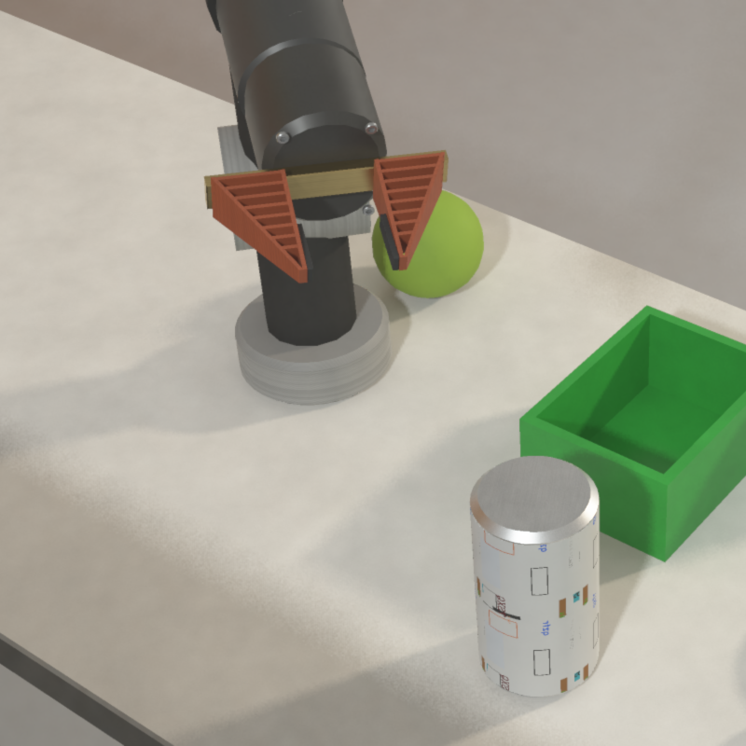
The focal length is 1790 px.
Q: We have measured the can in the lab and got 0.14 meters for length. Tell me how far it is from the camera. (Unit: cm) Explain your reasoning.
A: Actual size = 14.0 cm (your figure)
Edge pixels: (534, 456), (534, 697)
Size in pixels = 697 - 456 = 241 px
Depth = focal length · actual size / size in pixels = 1790 · 14.0 / 241 = 104.0 cm
